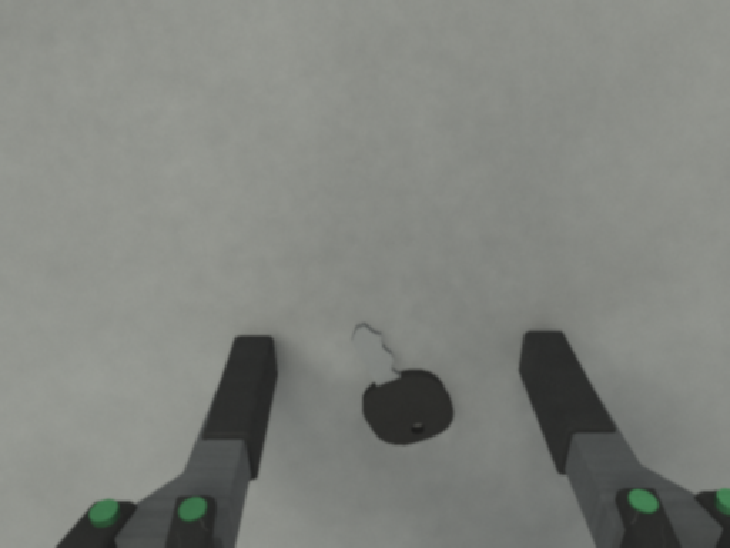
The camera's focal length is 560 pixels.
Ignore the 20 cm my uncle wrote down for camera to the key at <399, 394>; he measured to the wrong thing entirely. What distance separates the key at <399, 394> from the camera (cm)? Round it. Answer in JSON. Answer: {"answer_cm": 15}
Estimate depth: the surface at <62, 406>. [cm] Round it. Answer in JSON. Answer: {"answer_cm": 15}
